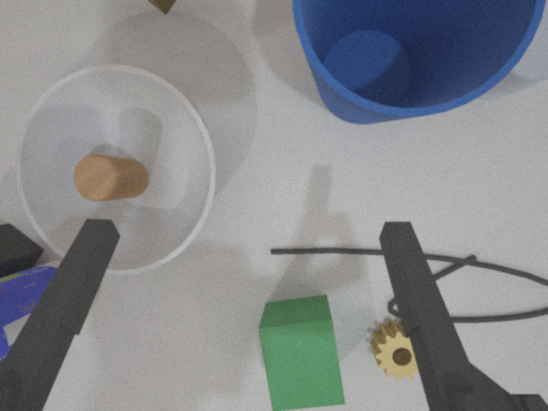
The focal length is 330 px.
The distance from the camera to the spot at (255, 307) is 22.9 centimeters.
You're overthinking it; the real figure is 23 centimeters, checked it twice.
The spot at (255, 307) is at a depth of 23 centimeters.
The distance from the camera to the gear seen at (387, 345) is 20.6 centimeters.
